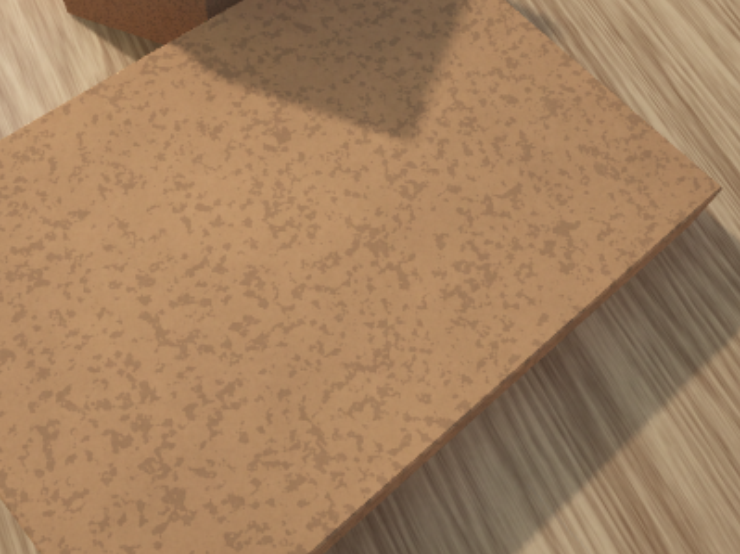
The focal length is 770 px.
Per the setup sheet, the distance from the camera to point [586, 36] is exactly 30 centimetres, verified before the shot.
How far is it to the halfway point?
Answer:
15 centimetres.
